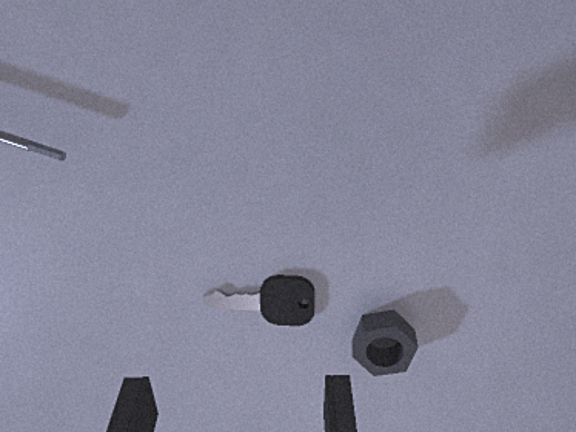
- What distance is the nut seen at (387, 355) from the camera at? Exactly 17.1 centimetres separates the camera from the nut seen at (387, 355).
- The camera is 17.1 centimetres from the nut seen at (387, 355).
